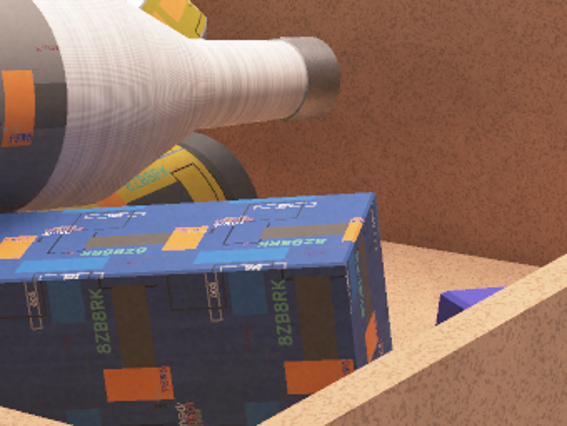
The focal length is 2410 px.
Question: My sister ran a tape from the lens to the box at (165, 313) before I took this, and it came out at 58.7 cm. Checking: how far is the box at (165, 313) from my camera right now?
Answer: 58.7 cm

